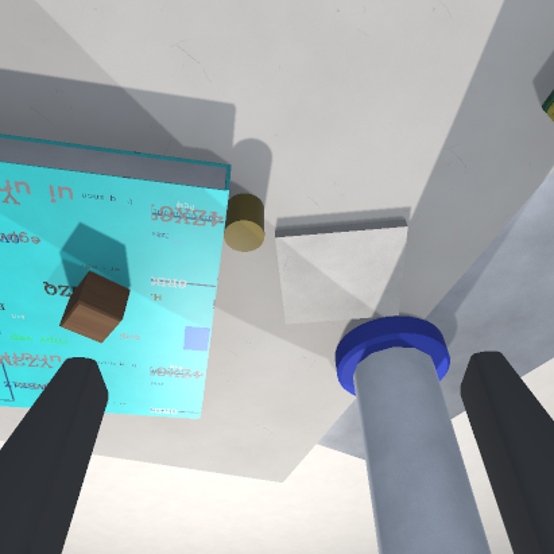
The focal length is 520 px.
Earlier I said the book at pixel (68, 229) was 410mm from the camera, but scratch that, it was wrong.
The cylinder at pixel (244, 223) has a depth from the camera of 294mm.
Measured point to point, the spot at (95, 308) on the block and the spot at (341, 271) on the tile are 158mm apart.
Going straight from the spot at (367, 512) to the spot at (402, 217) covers 2134mm.
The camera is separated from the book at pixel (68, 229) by 295mm.
